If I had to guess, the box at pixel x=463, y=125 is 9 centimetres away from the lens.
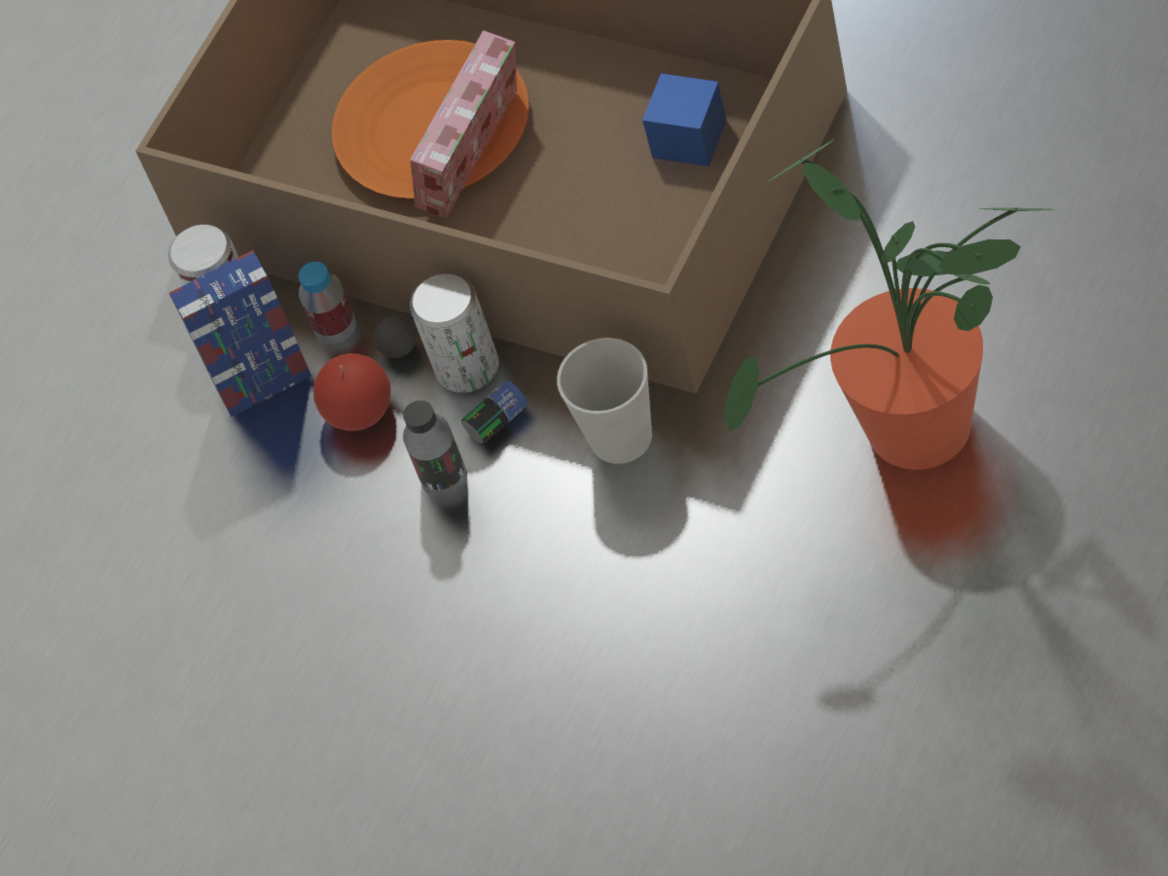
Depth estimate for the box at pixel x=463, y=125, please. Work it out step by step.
True span ≈ 19.9 cm
Edges: (417, 207), (510, 40)
Apparent span = sqrt((510 - 417)^2 + (207 - 40)^2) = 191 px
Focal length ≈ 3140 px
Depth = focal length * true span / apparent span = 3140 * 19.9 / 191 = 327.2 cm
